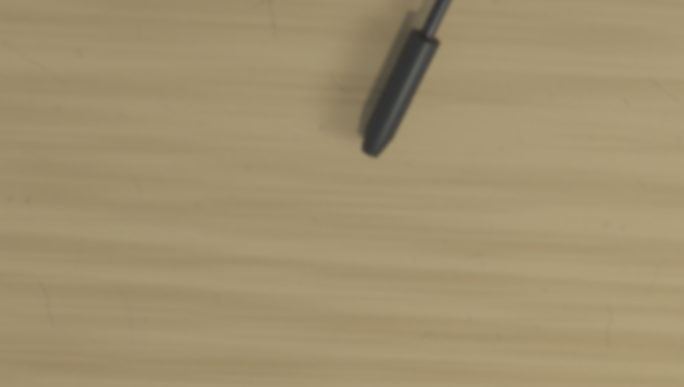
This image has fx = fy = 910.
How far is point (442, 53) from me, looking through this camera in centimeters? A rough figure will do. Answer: It's about 24cm away.
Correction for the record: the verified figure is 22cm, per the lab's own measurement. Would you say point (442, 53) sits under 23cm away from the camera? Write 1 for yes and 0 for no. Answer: 1
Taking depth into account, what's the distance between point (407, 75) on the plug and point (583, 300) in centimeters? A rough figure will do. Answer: It comes to 9cm.
